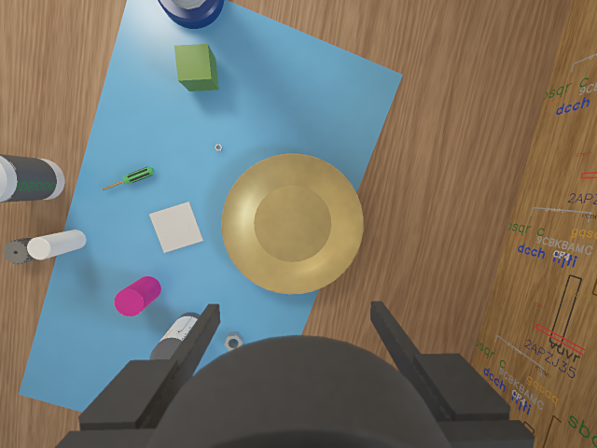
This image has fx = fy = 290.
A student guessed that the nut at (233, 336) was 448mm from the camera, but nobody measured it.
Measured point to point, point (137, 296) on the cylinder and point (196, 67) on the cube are 316mm apart.
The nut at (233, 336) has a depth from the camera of 452mm.
